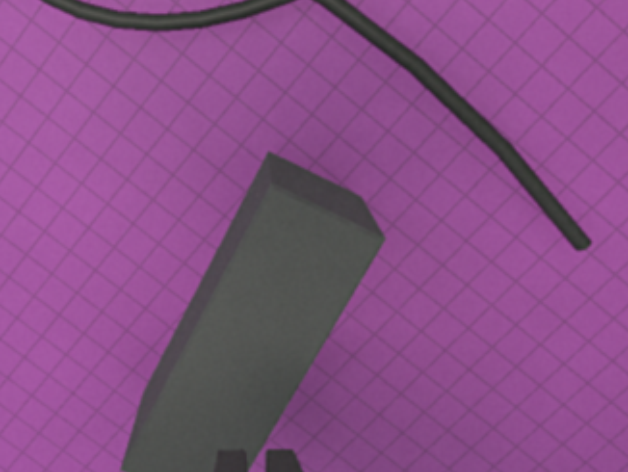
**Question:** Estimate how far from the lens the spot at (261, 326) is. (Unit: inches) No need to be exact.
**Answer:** 8 in

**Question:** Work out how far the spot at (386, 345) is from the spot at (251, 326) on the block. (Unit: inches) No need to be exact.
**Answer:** 3 in

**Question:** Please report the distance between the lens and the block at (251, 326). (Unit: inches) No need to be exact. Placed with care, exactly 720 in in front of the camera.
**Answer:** Roughly 8 in. The 720 in figure must have the wrong number or unit.

